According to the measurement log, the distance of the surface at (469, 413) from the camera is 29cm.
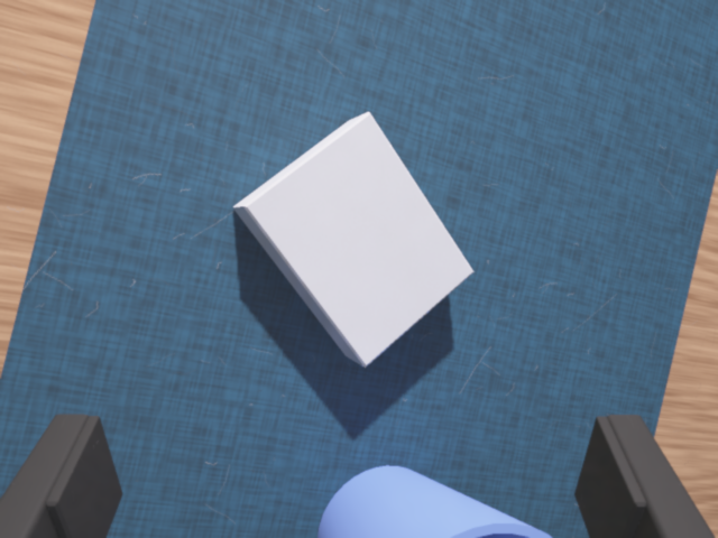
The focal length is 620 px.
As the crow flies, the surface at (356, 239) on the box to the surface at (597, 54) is 16cm.
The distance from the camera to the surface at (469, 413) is 29cm.
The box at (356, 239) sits 24cm from the camera.
